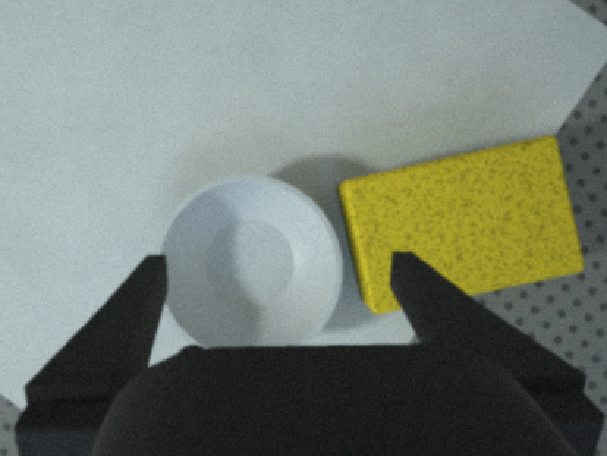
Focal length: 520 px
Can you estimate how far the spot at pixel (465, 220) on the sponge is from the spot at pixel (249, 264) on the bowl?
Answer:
Around 4.5 in.
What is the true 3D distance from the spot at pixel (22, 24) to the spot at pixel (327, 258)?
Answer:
Around 8.5 in.
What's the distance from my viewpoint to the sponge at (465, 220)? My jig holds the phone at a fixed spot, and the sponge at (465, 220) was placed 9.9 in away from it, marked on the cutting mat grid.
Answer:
9.9 in.
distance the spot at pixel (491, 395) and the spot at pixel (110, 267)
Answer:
Around 10 in.
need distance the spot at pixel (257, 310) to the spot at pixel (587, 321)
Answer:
Around 7 in.
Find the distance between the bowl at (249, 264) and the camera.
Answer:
Around 10.9 in.
